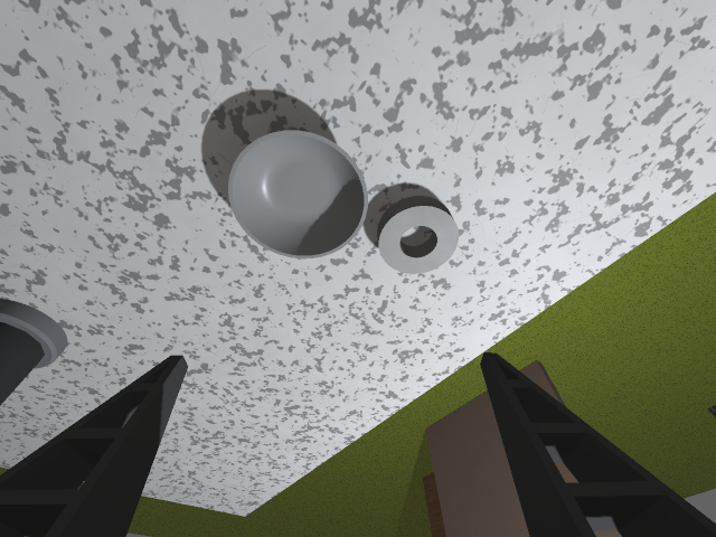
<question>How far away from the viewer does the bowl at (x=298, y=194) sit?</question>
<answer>271 millimetres.</answer>
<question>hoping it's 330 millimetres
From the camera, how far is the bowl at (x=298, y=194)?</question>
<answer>271 millimetres.</answer>
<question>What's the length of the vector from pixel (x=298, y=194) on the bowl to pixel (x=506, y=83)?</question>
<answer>171 millimetres.</answer>
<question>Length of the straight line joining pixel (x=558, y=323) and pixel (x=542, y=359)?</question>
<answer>279 millimetres.</answer>
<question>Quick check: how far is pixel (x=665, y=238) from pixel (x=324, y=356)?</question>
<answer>1636 millimetres.</answer>
